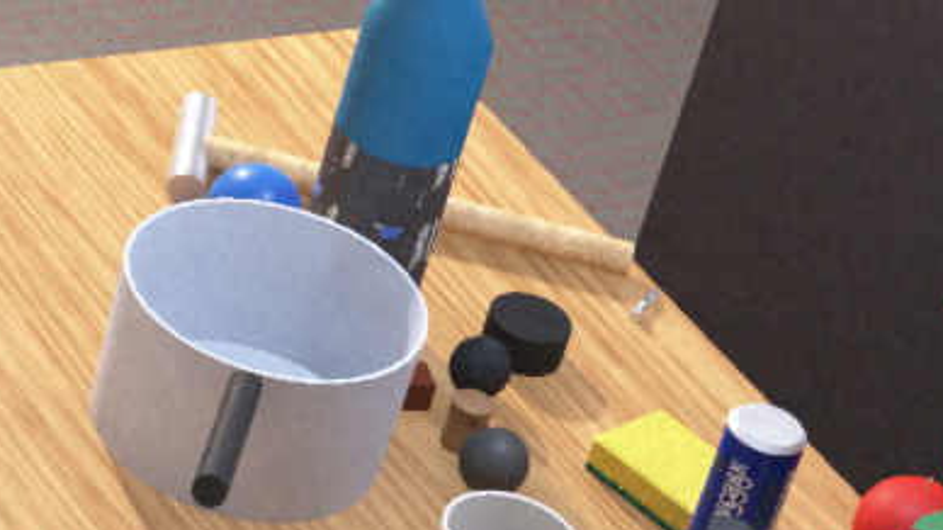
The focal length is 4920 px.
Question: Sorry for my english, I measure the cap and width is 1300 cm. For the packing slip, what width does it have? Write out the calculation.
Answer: 1300 cm can't be right, so I'll go by the picture.
Distance from the camera ≈ 335.8 cm
Endpoints: (485, 321), (565, 347)
Size in pixels = √((565 - 485)² + (347 - 321)²) = 84 px
Actual size = distance from the camera × size in pixels / focal length = 335.8 × 84 / 4920 = 5.7 cm
